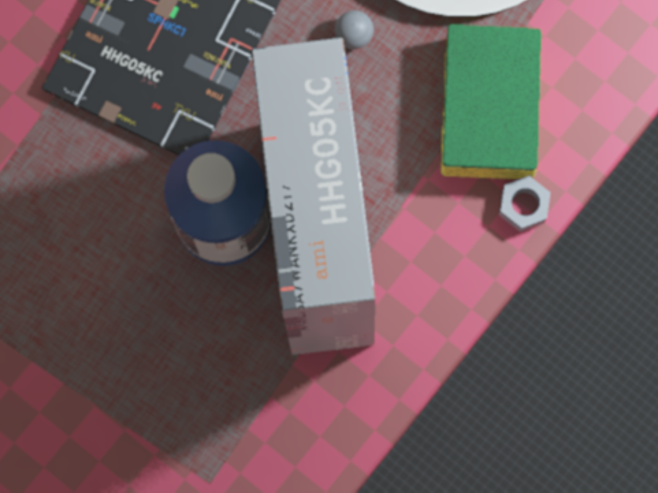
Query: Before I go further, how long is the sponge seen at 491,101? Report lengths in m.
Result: 0.11 metres
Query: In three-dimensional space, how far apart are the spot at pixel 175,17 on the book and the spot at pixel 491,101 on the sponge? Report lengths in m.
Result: 0.24 metres
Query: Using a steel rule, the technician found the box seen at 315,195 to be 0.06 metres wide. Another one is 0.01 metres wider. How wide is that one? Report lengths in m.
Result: 0.07 metres
